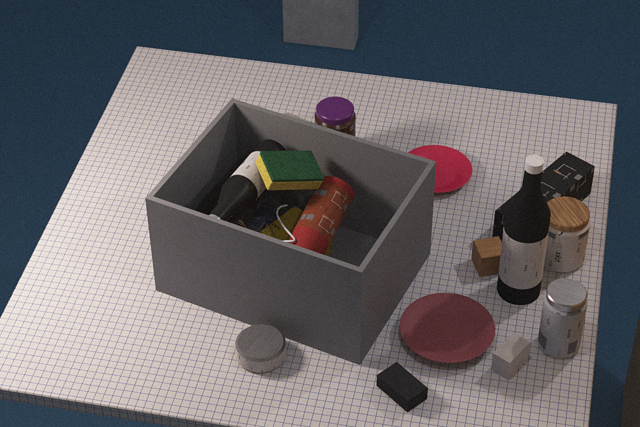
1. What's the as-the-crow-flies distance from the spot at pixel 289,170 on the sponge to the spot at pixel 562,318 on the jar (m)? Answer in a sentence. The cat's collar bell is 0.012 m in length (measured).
It comes to 0.53 m.
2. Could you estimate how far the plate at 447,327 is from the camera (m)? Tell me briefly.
Somewhere near 2.5 m.
